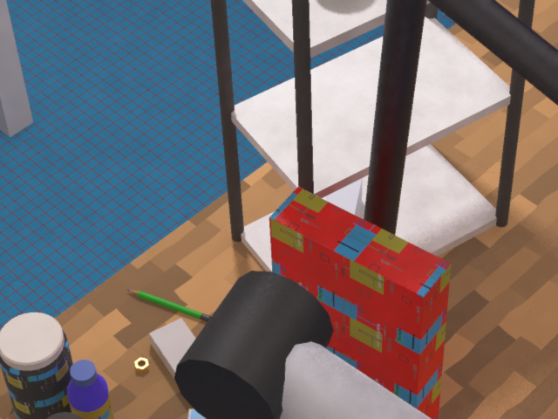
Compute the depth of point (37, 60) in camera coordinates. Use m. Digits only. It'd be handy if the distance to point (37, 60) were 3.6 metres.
3.59

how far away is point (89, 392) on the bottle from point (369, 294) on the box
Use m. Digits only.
0.36

